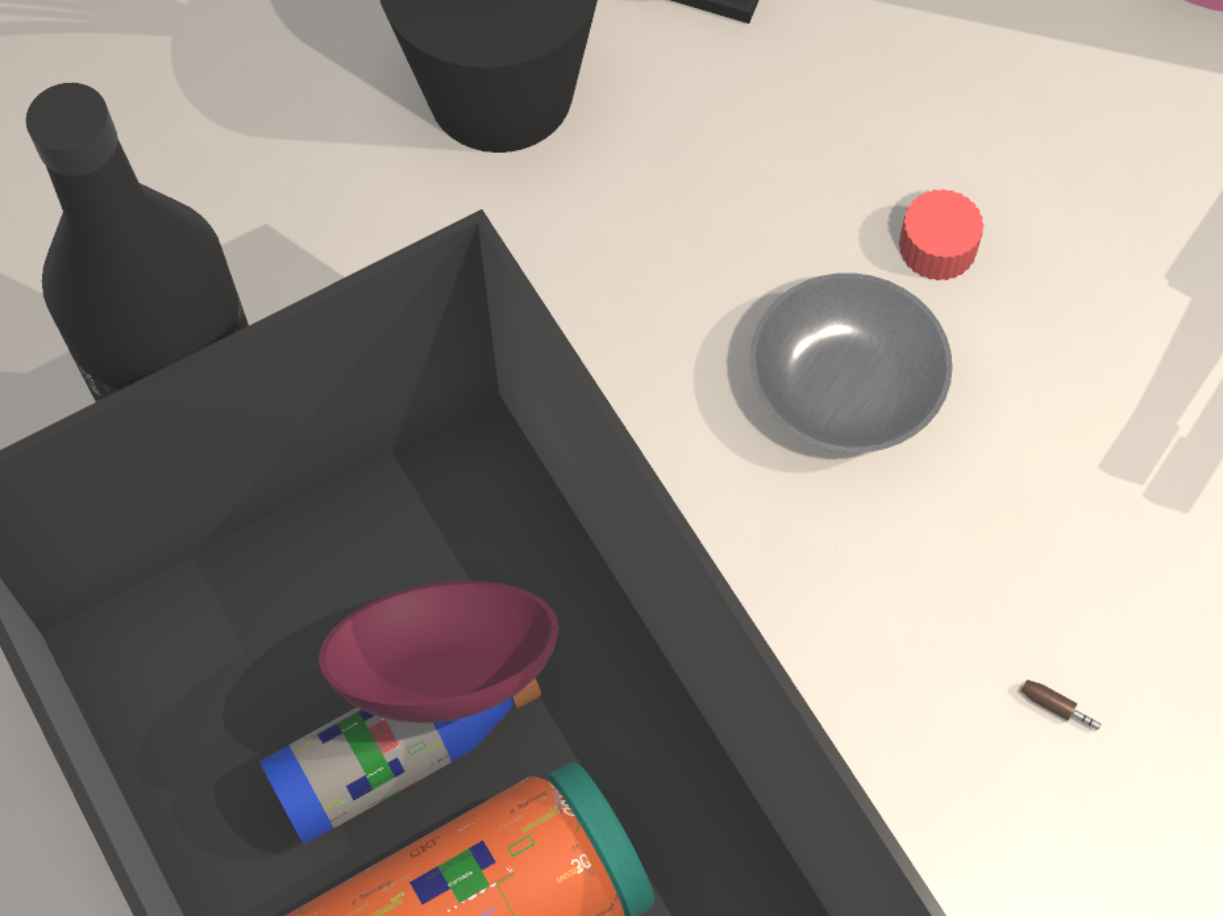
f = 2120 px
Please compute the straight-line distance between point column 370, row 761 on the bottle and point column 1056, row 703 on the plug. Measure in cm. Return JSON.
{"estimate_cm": 31.9}
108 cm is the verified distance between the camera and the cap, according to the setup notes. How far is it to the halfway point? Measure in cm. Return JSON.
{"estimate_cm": 54}
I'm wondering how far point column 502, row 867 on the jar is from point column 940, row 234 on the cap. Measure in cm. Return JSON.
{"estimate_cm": 40.6}
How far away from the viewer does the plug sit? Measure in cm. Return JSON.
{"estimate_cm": 99}
